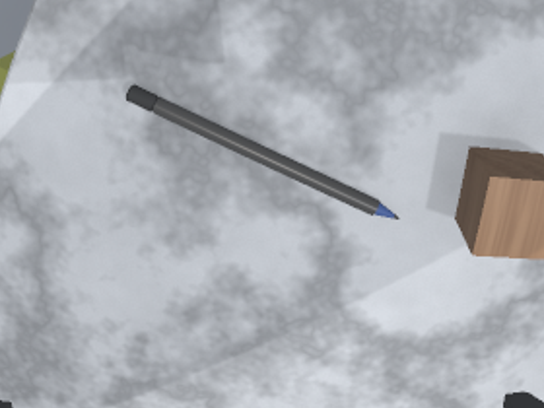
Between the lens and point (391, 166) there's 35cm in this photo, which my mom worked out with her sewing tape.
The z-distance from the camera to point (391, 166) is 35cm.
